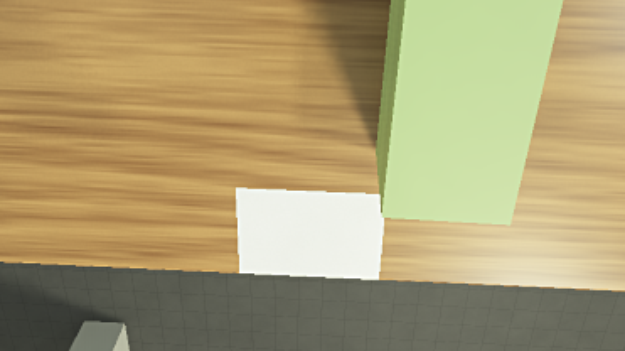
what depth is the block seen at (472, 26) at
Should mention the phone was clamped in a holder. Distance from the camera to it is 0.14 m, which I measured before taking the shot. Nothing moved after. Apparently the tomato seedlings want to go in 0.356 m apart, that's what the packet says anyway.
0.14 m
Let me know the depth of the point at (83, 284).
about 1.274 m
